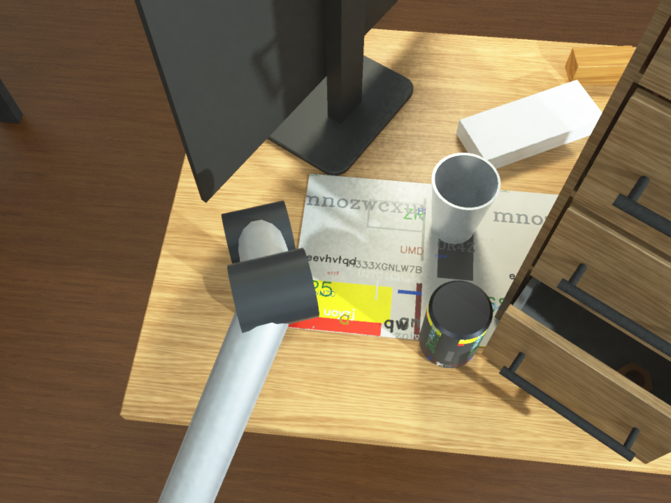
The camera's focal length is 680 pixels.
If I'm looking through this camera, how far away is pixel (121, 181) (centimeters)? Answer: 211 cm.
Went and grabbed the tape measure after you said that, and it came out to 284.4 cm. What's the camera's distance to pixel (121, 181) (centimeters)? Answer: Using the given value, 284.4 cm.
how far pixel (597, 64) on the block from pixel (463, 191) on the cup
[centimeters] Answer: 43.8 cm
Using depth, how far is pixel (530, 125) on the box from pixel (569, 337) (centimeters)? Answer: It comes to 43.7 cm.
